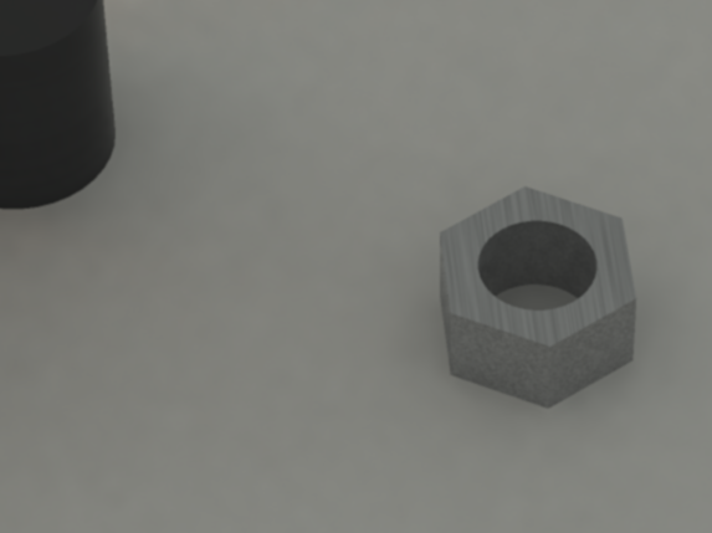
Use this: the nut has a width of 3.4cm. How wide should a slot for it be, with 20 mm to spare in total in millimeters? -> 54 mm
